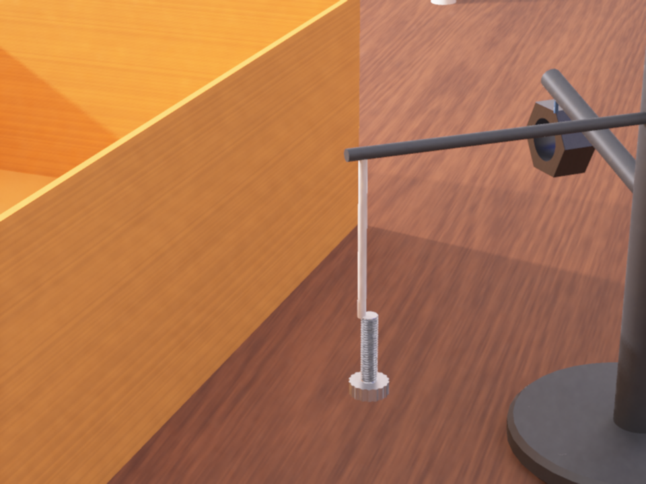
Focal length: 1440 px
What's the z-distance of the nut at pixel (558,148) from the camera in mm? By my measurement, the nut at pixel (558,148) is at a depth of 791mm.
791mm

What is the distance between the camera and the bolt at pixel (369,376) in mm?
approximately 676mm

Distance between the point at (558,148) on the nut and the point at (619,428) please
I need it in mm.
approximately 157mm

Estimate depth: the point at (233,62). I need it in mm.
approximately 1026mm

